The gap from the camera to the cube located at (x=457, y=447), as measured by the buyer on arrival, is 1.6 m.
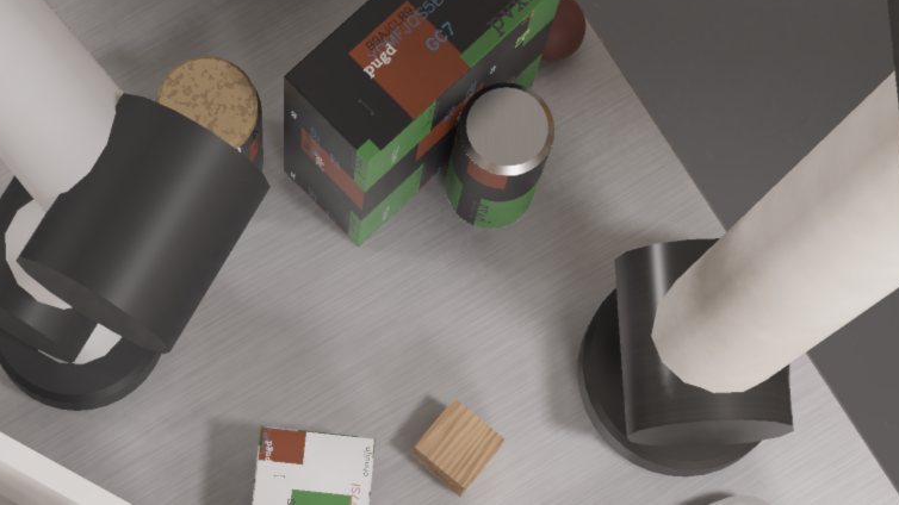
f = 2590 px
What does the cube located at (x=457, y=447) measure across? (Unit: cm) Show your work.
Distance ~ 160.0 cm (given)
Endpoints: (432, 426), (482, 467)
Span in pixels = sqrt((482 - 432)**2 + (467 - 426)**2) = 65 px
True span = distance * span in pixels / focal length = 160.0 * 65 / 2590 = 4.0 cm
